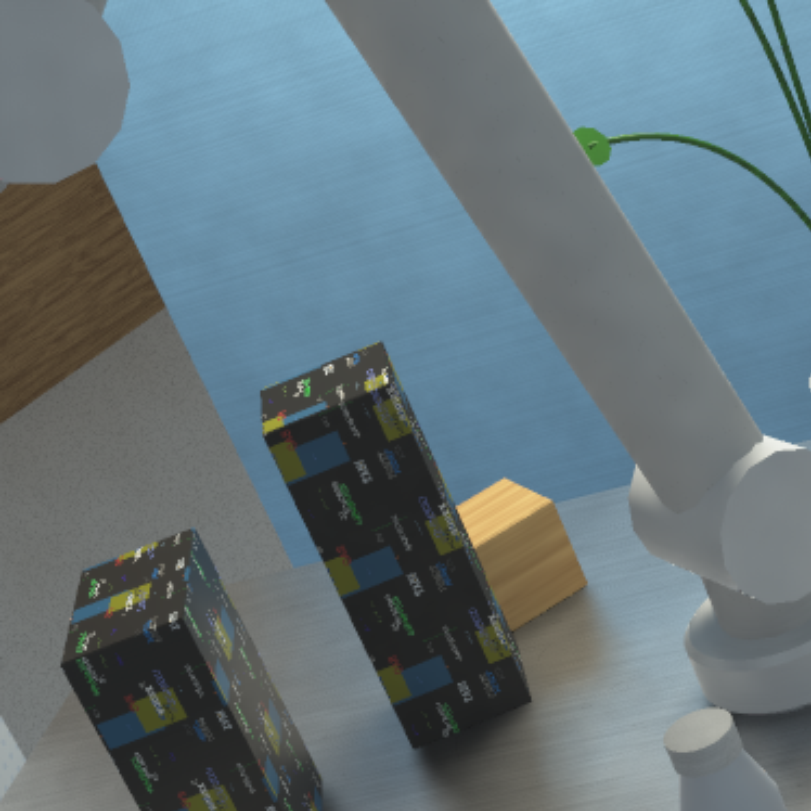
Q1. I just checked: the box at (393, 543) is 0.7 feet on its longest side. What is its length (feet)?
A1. 0.7 feet

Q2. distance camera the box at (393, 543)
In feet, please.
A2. 4 feet

